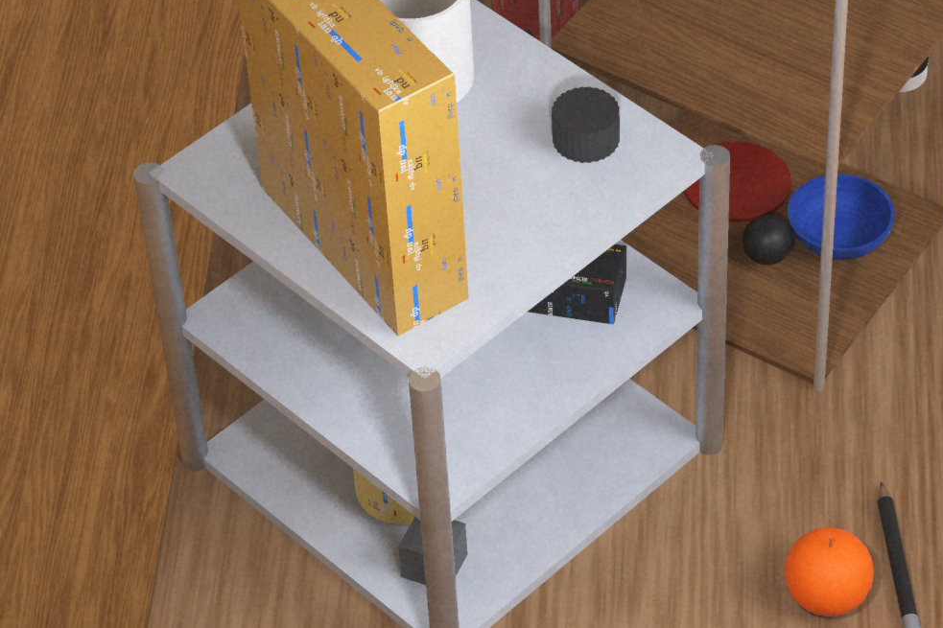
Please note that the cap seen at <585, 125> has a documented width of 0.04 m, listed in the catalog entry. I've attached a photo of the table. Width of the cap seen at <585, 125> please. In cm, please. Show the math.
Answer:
Physical span: about 4.0 cm, as given
Answer: 4.0 cm
